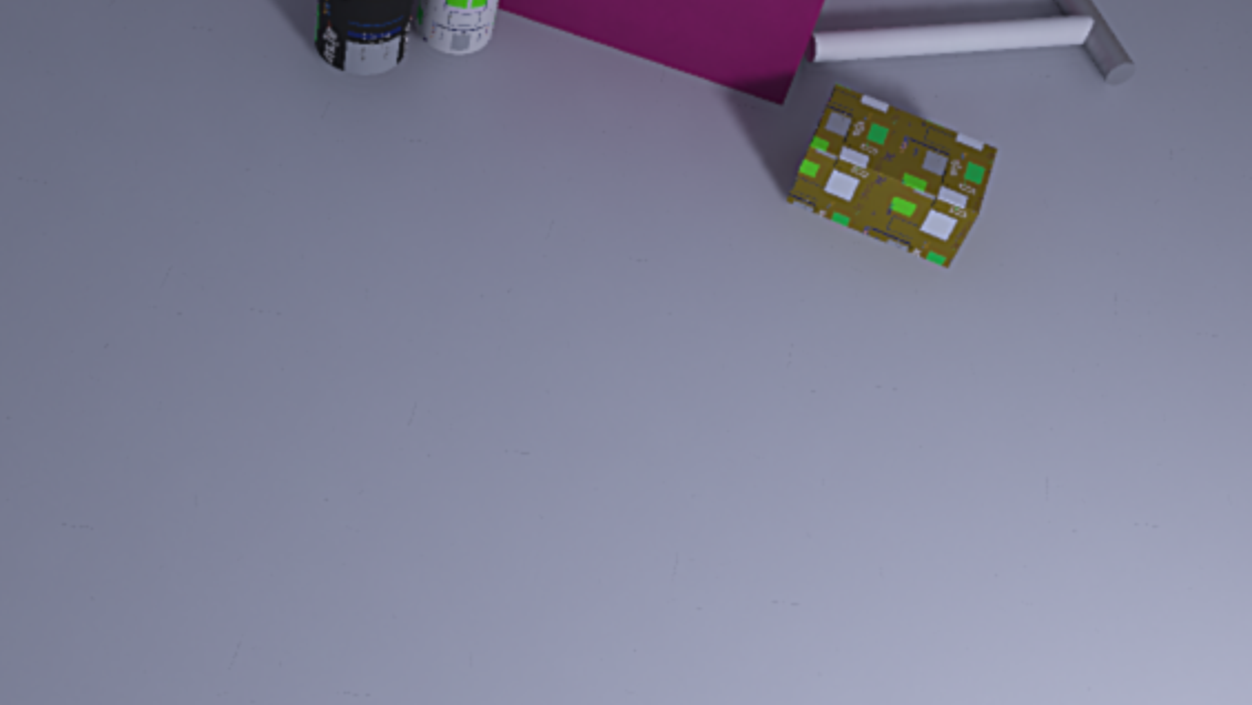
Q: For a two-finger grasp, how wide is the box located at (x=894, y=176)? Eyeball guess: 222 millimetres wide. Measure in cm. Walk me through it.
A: Distance: about 117.3 cm
Opposite edges: (811, 144), (978, 210)
Size in pixels = sqrt((978 - 811)^2 + (210 - 144)^2) = 180 px
Focal length: about 1620 px
True size = distance * size in pixels / focal length = 117.3 * 180 / 1620 = 13.0 cm
